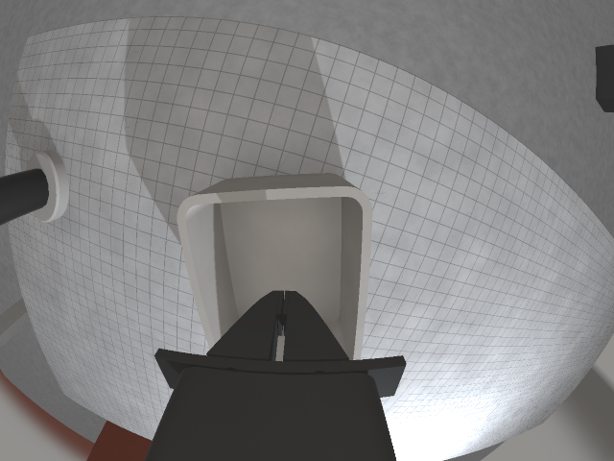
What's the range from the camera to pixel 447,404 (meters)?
~0.358 m
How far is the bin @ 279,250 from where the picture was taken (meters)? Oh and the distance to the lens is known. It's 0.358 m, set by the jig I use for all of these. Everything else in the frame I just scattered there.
0.358 m
